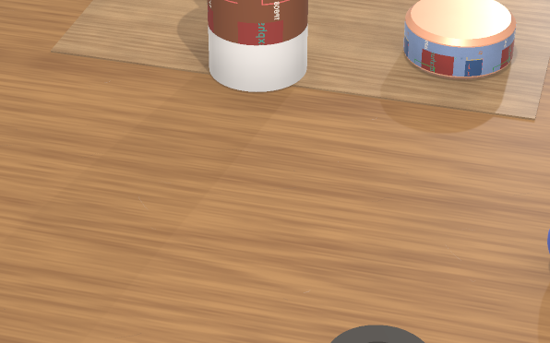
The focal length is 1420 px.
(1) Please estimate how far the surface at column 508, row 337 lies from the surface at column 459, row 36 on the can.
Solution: 304 millimeters
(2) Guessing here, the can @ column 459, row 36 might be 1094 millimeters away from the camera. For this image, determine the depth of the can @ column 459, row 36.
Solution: 1066 millimeters
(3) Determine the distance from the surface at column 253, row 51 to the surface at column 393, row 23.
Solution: 161 millimeters
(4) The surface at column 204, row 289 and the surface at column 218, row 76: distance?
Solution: 250 millimeters
